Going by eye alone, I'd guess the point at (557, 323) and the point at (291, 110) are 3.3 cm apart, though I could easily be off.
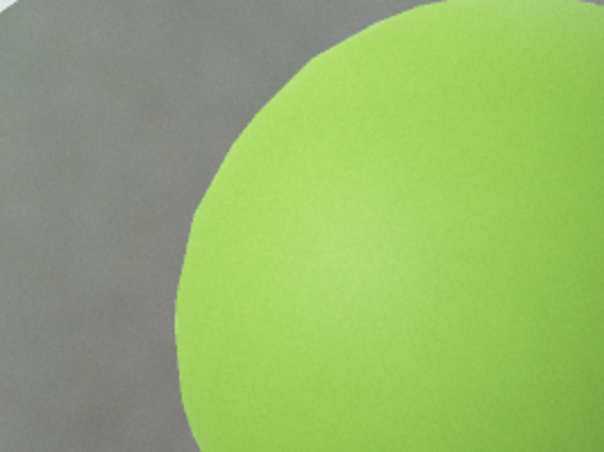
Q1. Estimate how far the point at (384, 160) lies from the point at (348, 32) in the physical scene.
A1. Approx. 15.7 cm

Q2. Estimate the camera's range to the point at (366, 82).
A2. Approx. 22.2 cm

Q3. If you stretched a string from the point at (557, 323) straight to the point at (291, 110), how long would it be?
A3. Approx. 4.3 cm

